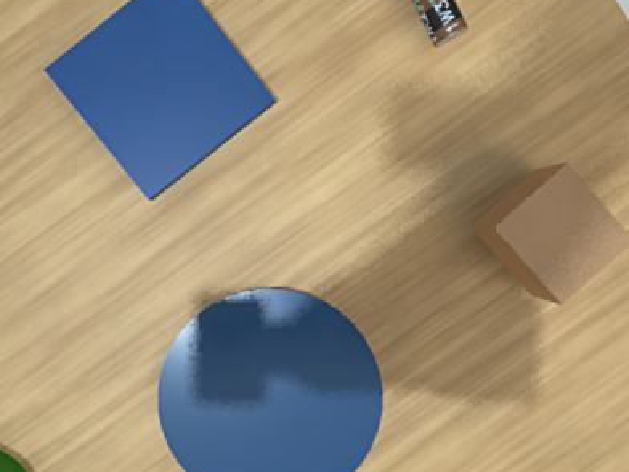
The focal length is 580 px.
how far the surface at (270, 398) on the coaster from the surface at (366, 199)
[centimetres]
That's roughly 9.2 cm.
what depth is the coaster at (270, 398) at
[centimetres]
Around 24.1 cm.
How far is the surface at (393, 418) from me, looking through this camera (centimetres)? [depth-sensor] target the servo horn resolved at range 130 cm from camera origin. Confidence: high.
24.6 cm or so.
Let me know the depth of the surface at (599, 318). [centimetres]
Roughly 24.6 cm.
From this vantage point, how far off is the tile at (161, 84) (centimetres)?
Roughly 23.5 cm.
